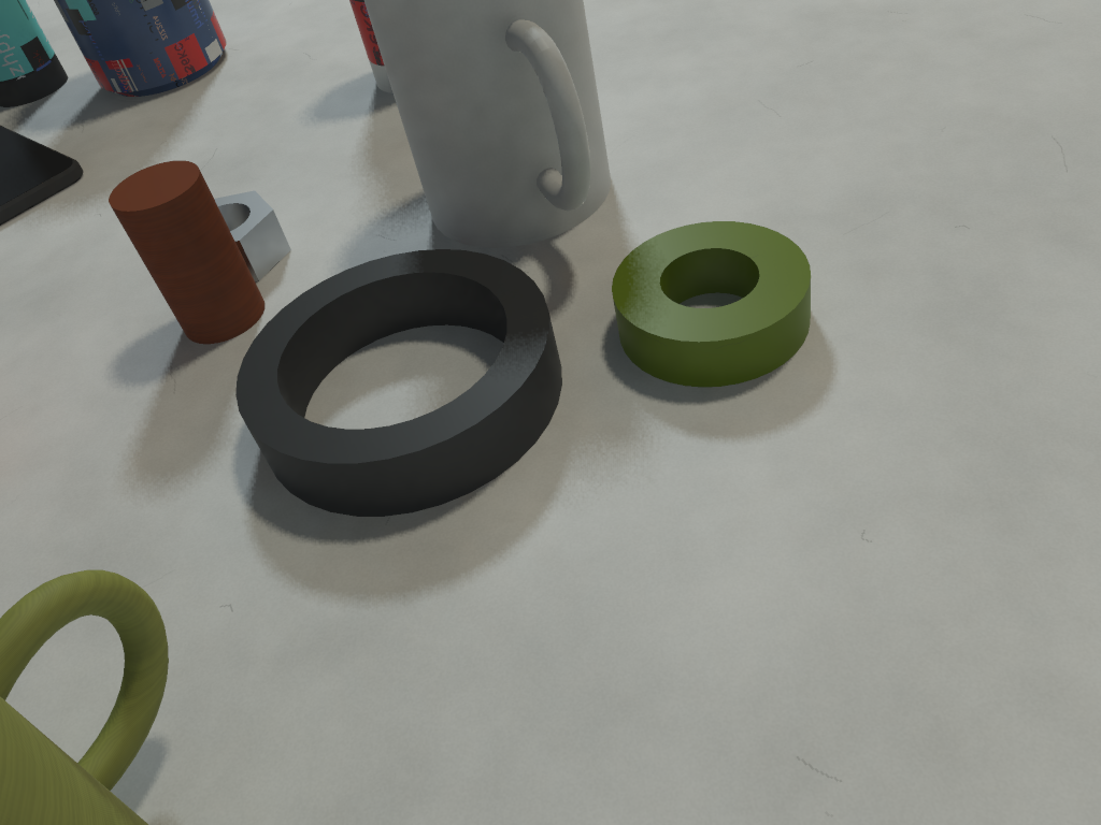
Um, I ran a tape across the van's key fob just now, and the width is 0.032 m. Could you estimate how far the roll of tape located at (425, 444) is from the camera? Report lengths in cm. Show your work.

Real size: about 9.6 cm
Endpoints: (252, 434), (553, 333)
Size in the image = sqrt((553 - 252)^2 + (434 - 333)^2) = 317 px
Focal length: about 950 px
Depth = focal length * real size / size in the image = 950 * 9.6 / 317 = 28.8 cm
